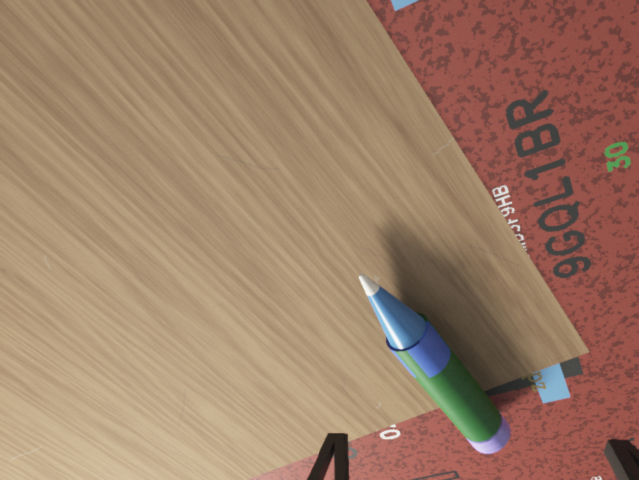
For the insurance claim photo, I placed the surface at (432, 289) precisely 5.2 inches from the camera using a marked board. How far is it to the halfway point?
That comes to 2.6 inches.
